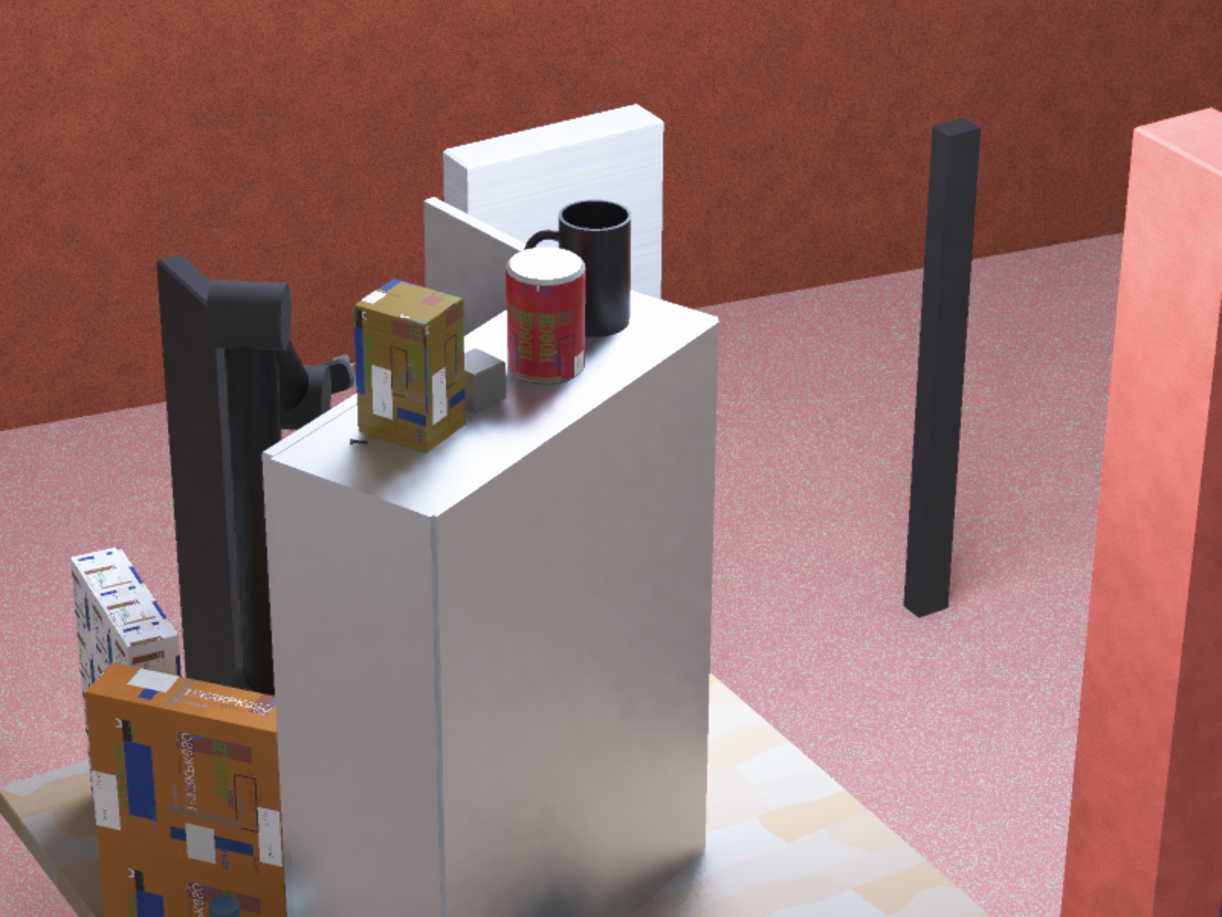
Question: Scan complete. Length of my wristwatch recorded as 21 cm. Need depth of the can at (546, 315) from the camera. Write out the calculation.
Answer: Real size: about 7.2 cm
Opposite edges: (506, 316), (584, 316)
Size in pixels = 584 - 506 = 78 px
Focal length: about 3200 px
Distance from the camera = focal length * real size / size in pixels = 3200 * 7.2 / 78 = 295.4 cm
